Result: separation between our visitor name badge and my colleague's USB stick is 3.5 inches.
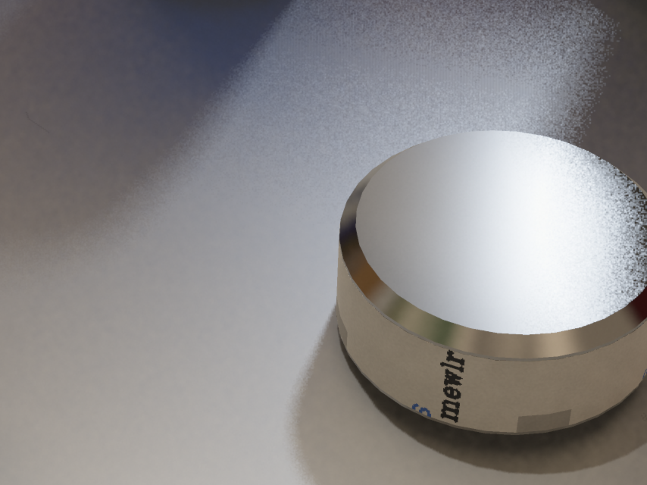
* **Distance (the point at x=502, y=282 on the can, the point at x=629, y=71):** 5.8 inches.
